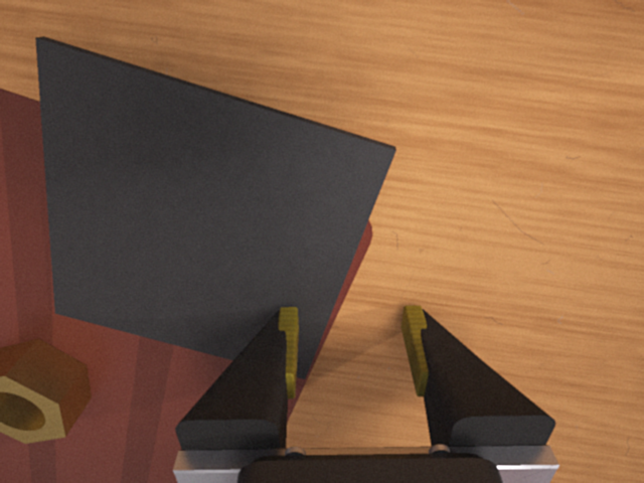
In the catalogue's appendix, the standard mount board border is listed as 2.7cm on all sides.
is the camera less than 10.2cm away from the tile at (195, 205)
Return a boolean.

False

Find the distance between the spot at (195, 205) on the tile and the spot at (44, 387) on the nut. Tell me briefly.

Approximately 10.4cm.

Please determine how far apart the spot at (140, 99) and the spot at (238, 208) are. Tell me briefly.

The distance is about 4.2cm.

